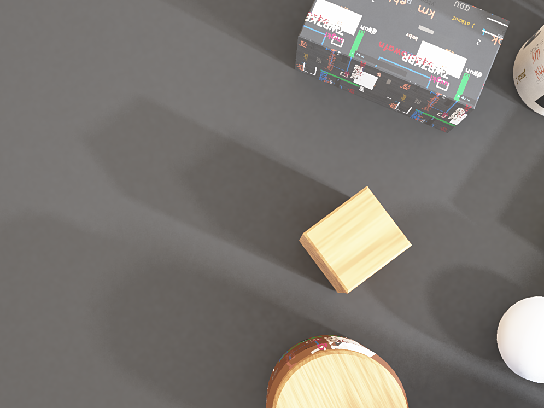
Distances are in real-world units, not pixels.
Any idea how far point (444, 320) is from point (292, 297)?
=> 4.3 inches
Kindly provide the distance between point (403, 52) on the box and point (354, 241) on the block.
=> 4.9 inches
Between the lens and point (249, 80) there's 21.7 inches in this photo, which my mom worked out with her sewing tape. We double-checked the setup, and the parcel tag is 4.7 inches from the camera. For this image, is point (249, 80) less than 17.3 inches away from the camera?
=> no
